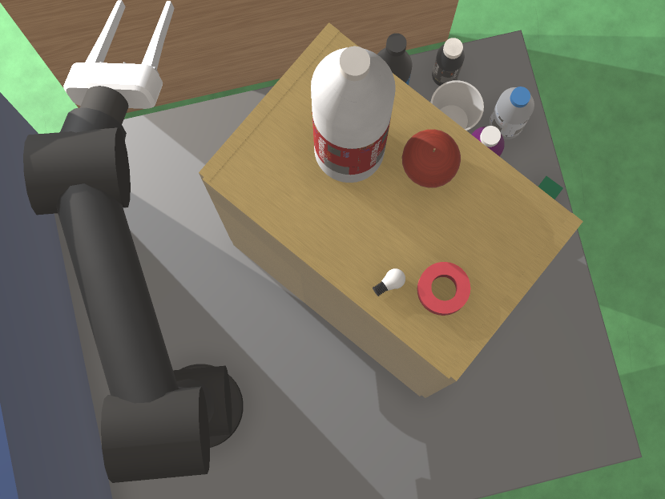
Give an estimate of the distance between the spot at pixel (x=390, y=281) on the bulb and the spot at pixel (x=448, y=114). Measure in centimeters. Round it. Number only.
59
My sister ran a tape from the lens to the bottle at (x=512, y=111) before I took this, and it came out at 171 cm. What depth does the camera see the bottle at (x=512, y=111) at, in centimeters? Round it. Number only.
171
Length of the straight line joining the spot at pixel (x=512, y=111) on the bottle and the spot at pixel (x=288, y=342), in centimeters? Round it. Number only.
51
